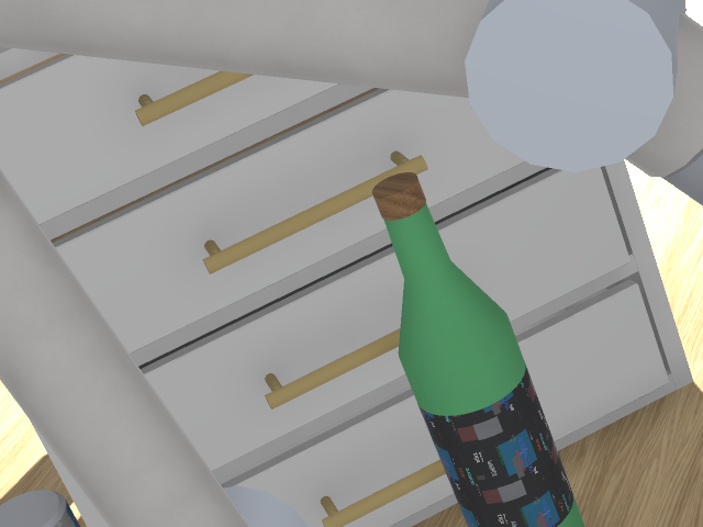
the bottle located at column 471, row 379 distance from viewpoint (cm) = 100
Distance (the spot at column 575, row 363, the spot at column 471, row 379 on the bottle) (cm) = 19
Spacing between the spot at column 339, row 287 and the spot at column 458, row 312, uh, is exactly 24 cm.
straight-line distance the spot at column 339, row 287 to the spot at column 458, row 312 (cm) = 24
